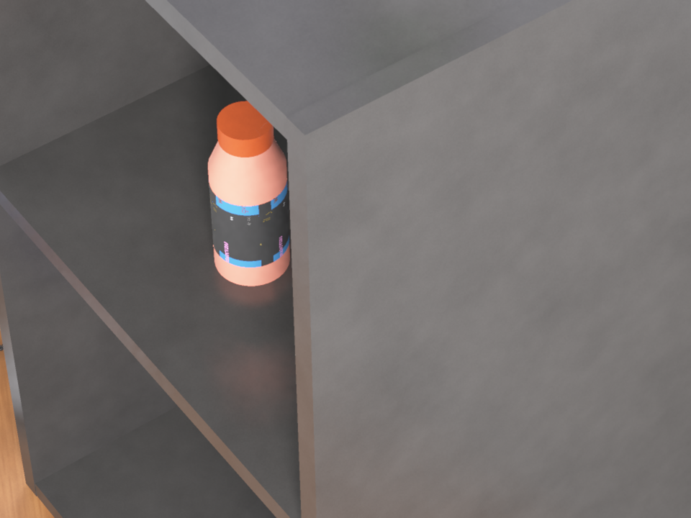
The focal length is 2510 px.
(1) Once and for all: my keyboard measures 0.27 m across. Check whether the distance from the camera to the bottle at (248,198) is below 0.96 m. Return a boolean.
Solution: False
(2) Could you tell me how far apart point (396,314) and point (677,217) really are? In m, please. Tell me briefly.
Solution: approx 0.186 m
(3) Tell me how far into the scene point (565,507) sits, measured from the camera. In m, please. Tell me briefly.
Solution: 1.413 m or so.
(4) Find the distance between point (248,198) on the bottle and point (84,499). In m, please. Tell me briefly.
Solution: Straight line: 0.391 m.
